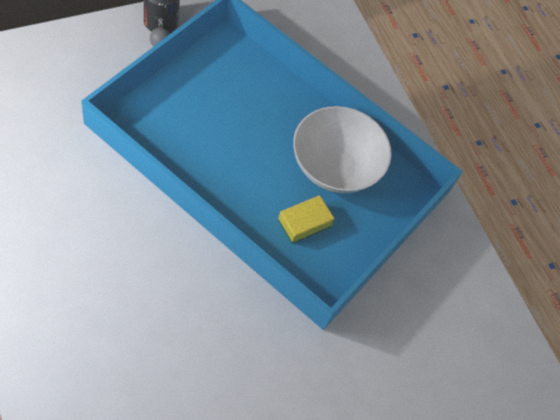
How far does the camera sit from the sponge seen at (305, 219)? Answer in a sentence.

The camera sees the sponge seen at (305, 219) at a depth of 1.52 m.

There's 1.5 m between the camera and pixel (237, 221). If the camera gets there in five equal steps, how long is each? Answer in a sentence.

It works out to 0.3 m.

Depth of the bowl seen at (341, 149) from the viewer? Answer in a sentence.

The camera is separated from the bowl seen at (341, 149) by 1.6 m.

